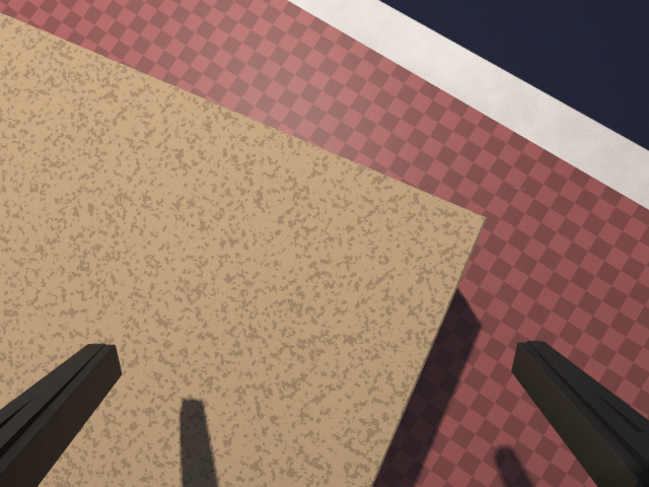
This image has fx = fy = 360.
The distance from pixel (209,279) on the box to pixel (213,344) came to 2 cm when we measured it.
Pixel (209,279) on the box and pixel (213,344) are 2 cm apart.
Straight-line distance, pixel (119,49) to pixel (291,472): 23 cm.
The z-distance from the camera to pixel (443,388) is 18 cm.
